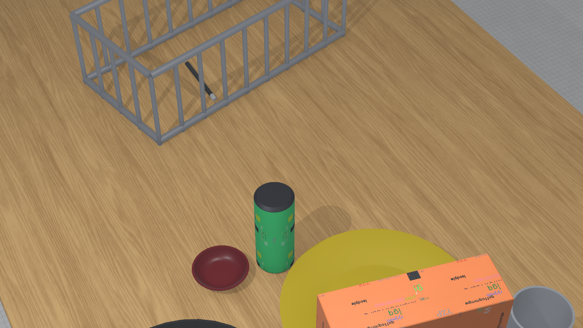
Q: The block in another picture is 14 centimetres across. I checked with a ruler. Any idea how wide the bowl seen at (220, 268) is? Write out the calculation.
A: Depth ≈ 124.8 cm
Endpoints: (191, 268), (248, 268)
Apparent span = 248 − 191 = 57 px
Focal length ≈ 920 px
Real span = depth × apparent span ÷ focal length = 124.8 × 57 ÷ 920 = 7.7 cm
